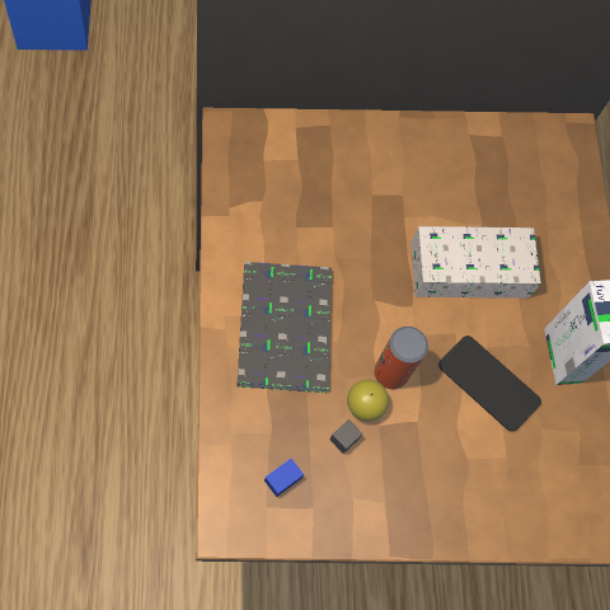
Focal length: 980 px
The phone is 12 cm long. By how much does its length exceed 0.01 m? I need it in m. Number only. 0.11
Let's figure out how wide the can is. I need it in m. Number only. 0.04
